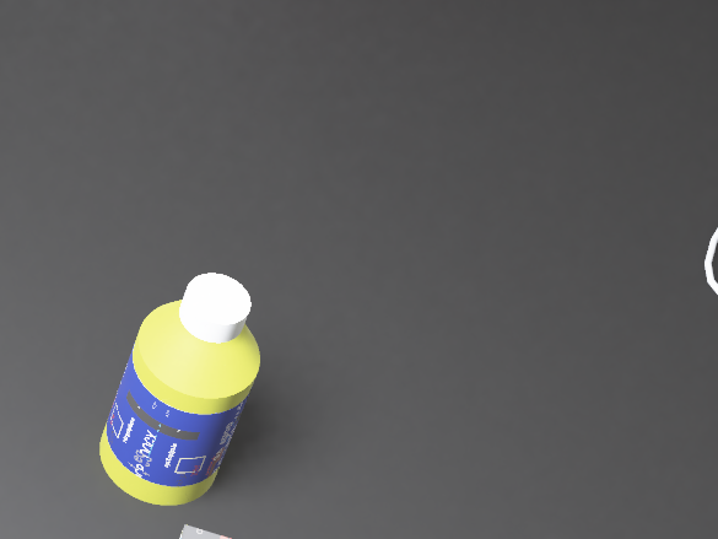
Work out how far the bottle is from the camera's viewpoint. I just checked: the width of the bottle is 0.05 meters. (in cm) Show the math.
Physical size = 5.0 cm (your figure)
Edges: (127, 366), (242, 410)
Size in pixels = sqrt((242 - 127)^2 + (410 - 366)^2) = 123 px
Focal length: about 3220 px
Distance from the camera = focal length * physical size / size in pixels = 3220 * 5.0 / 123 = 130.9 cm
